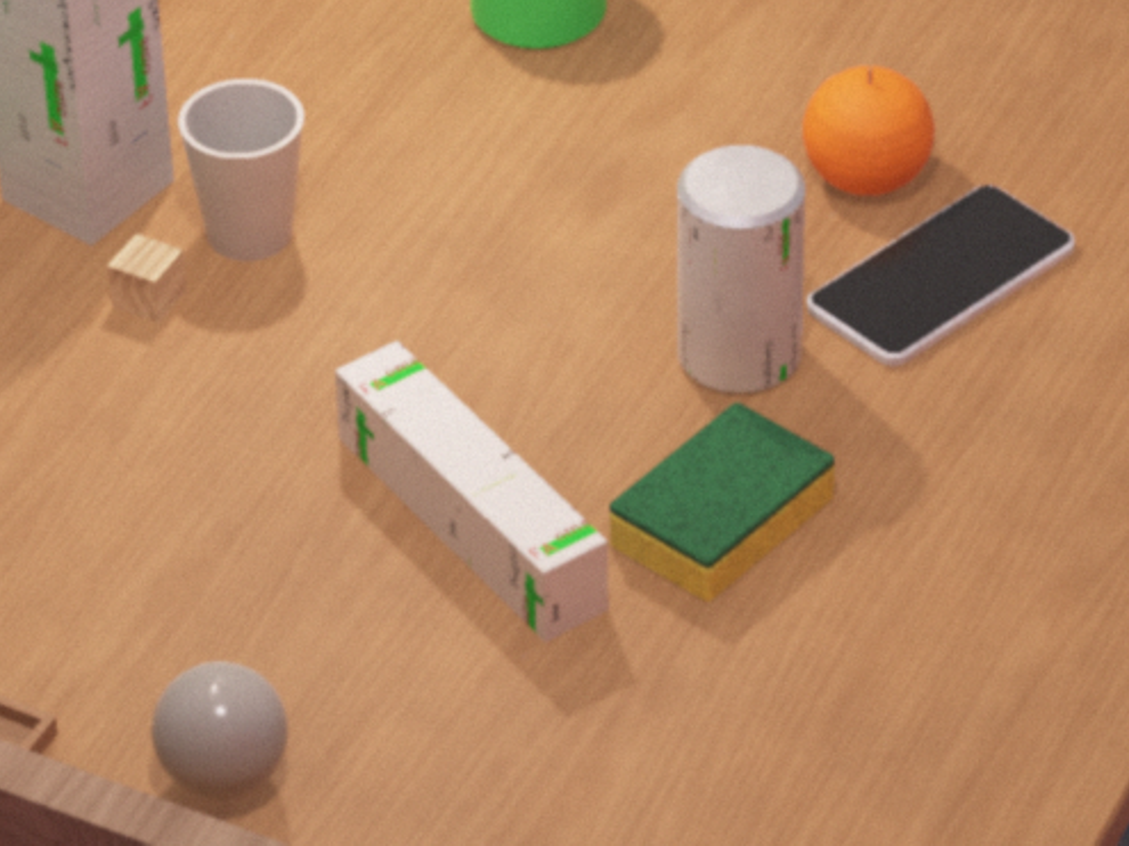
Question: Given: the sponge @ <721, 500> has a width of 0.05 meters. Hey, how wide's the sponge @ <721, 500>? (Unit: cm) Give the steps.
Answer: Real size = 5.0 cm (from the question)
Answer: 5.0 cm
